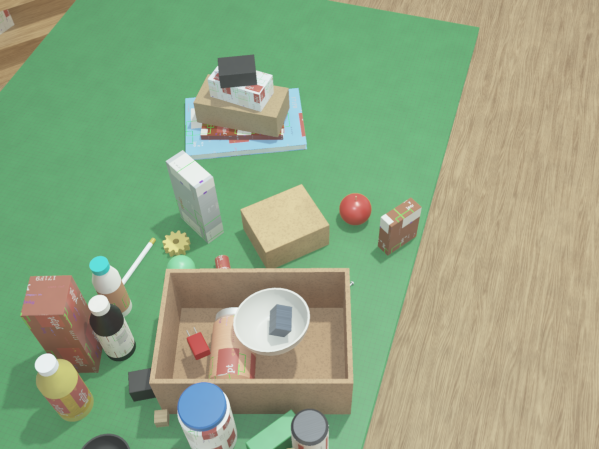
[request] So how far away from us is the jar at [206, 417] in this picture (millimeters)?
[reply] It's 984 mm away.
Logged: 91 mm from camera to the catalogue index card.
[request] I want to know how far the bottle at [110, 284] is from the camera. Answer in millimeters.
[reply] Somewhere near 1154 mm.
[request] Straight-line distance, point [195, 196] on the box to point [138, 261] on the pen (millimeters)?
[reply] About 183 mm, straight-line.
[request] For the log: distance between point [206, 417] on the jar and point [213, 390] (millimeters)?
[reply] 40 mm or so.
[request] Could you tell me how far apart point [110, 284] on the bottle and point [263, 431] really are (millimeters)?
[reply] roughly 349 mm
